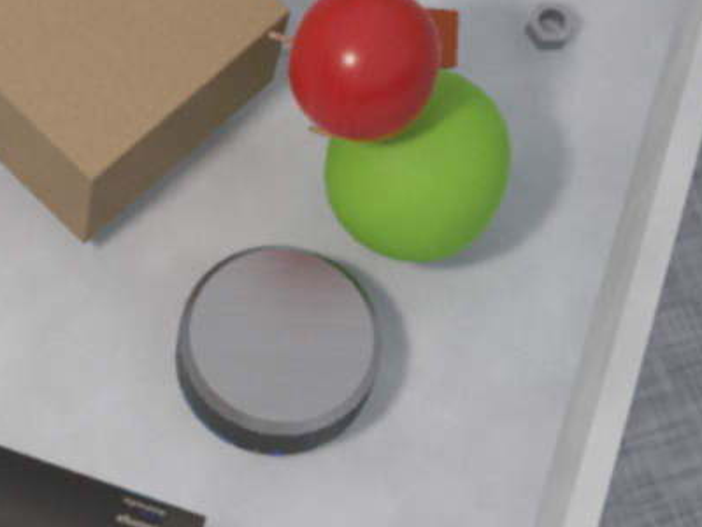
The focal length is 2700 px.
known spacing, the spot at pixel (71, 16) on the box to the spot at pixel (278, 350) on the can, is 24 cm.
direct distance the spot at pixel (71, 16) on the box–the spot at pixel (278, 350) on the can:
24 cm.
